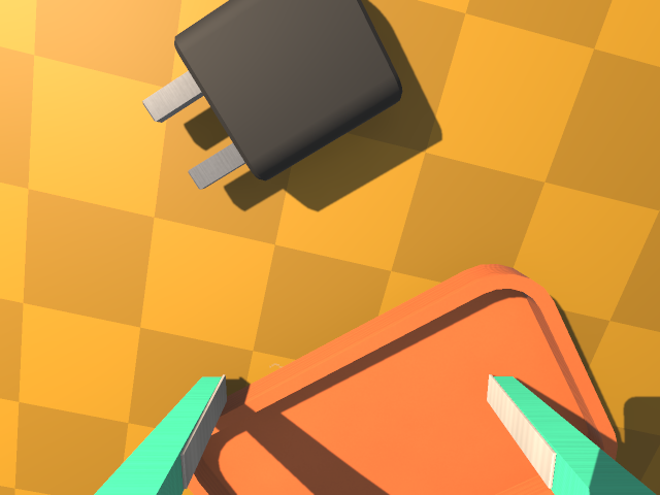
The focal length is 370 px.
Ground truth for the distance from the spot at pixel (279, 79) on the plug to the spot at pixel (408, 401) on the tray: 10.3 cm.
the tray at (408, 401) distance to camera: 12.2 cm.
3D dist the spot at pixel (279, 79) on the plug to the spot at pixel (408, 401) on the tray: 10.3 cm.
